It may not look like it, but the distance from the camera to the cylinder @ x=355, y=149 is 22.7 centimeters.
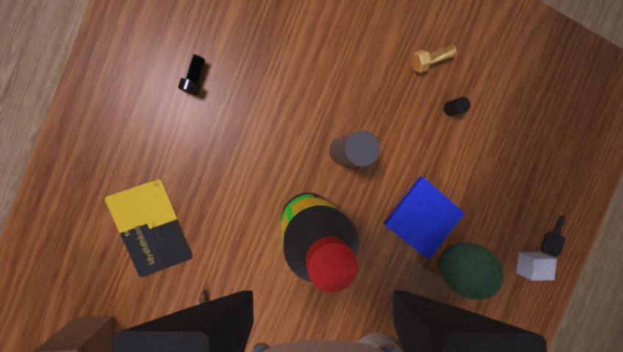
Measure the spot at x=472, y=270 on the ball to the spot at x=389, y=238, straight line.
8.8 centimeters
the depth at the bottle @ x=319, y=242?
17.2 centimeters
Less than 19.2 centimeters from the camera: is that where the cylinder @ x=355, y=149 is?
no
